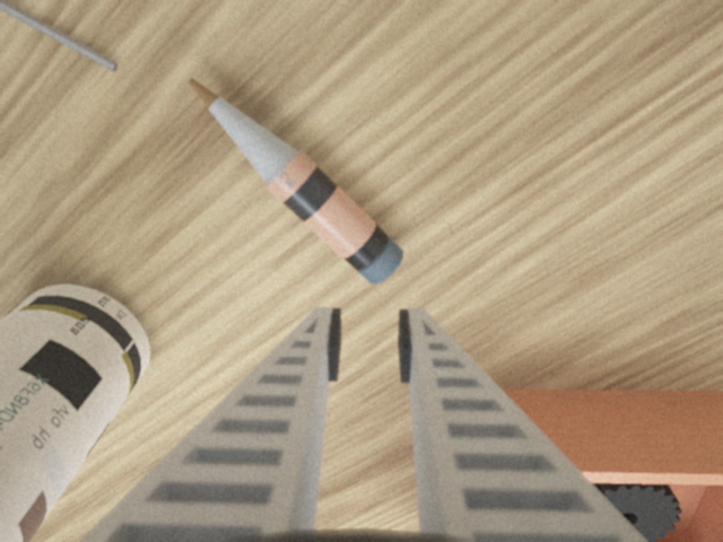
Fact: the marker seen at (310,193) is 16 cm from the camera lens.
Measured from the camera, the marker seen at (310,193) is 16 cm away.
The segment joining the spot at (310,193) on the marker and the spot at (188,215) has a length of 6 cm.
